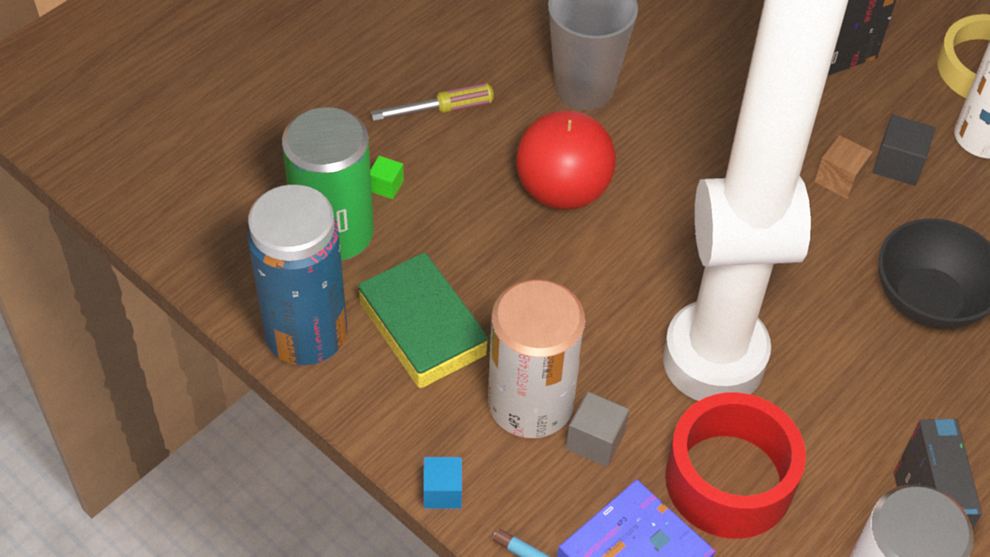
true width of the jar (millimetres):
63
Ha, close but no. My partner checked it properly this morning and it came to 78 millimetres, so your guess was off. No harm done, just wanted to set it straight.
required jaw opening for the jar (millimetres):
78
